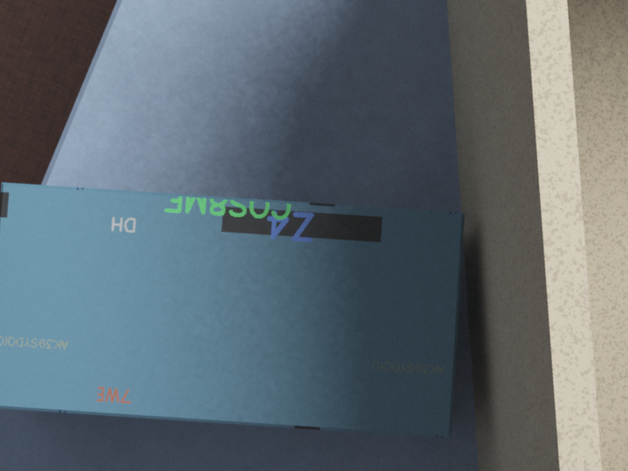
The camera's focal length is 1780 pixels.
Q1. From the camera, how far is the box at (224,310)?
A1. about 19.8 in

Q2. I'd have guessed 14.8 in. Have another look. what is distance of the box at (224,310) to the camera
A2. about 19.8 in

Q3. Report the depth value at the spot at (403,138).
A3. about 22.9 in

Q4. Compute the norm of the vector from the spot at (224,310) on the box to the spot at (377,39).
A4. about 5 in

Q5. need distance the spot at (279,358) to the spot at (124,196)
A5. about 2.5 in

